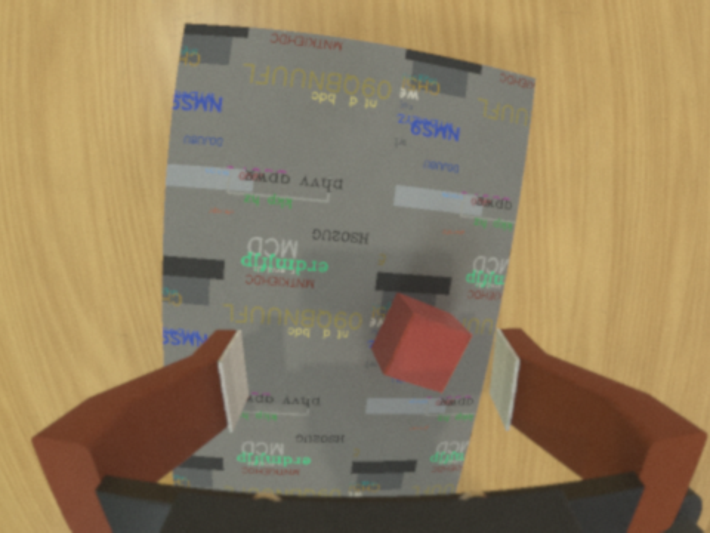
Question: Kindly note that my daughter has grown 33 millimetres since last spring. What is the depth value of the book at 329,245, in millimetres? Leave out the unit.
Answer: 203

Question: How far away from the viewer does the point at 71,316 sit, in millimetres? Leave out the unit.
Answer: 211

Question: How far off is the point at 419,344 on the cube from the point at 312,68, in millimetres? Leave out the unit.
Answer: 122

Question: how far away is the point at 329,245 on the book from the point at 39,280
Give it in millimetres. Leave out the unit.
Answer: 150

